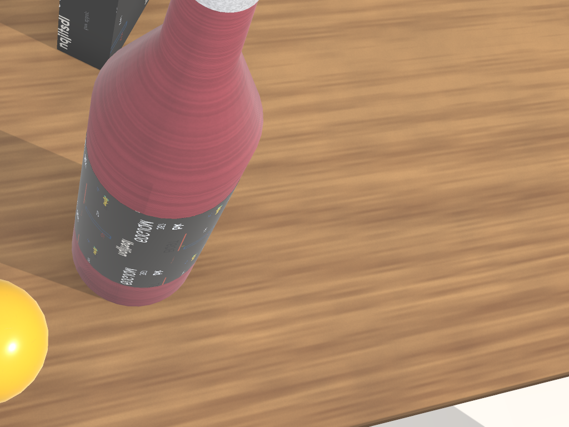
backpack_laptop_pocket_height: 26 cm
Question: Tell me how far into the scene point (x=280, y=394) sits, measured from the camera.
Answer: Roughly 55.2 cm

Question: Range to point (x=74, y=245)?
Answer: Roughly 53.2 cm

